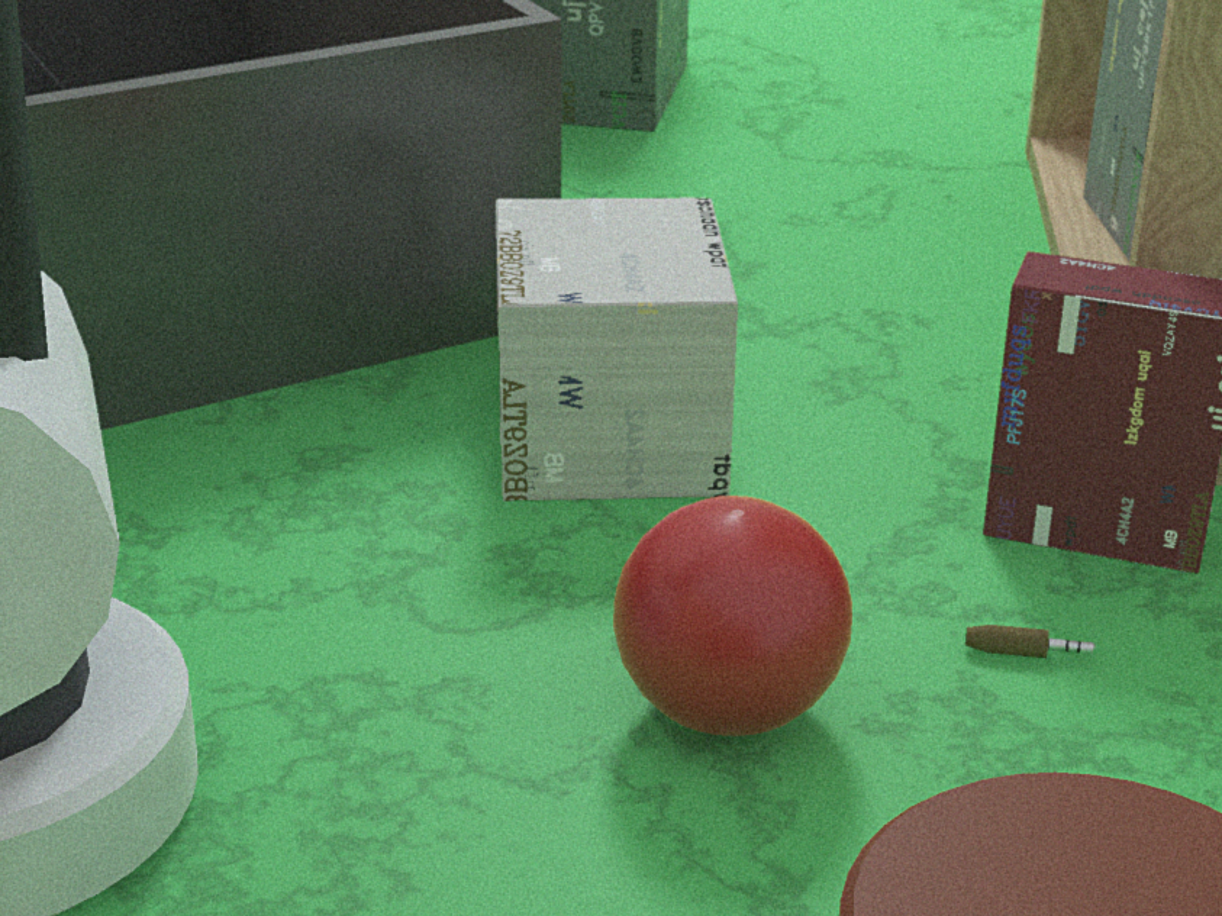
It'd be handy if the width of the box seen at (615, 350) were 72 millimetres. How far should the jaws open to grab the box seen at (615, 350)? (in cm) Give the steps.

Distance from the camera ≈ 68.1 cm
Edges: (498, 350), (735, 345)
Size in the image = sqrt((735 - 498)^2 + (350 - 345)^2) = 237 px
Focal length ≈ 2120 px
True size = distance from the camera * size in the image / focal length = 68.1 * 237 / 2120 = 7.6 cm
